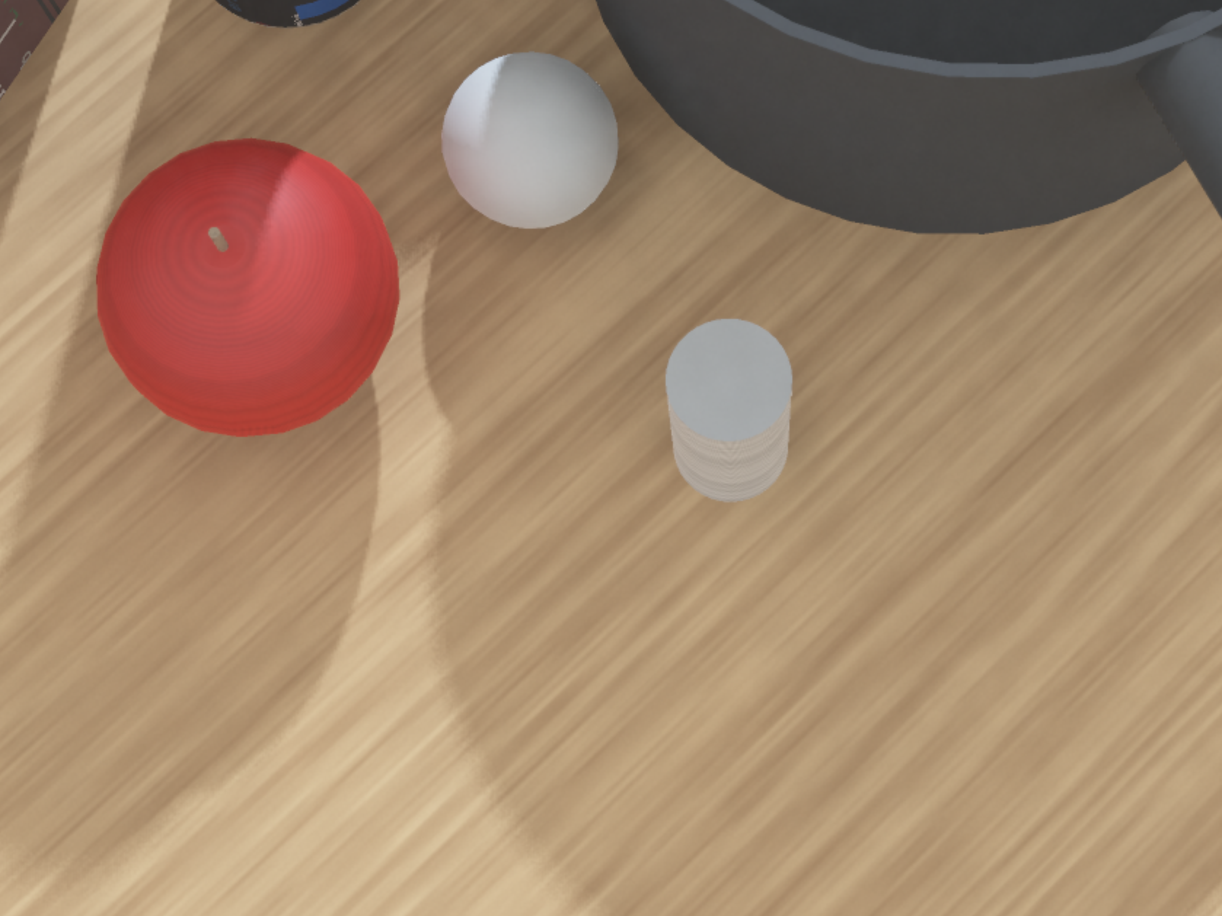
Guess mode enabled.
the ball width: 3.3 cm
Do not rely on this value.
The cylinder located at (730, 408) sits 58 cm from the camera.
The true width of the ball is 4.2 cm.
